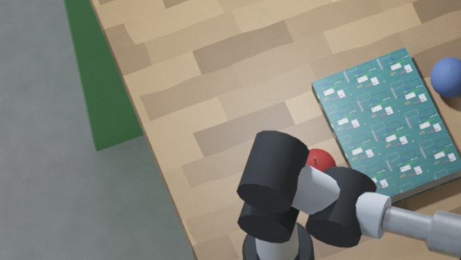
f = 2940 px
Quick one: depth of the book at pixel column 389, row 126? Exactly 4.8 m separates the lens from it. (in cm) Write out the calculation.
Distance = 480.0 cm (from the question)
There's nothing to calculate: the depth is 480.0 cm.
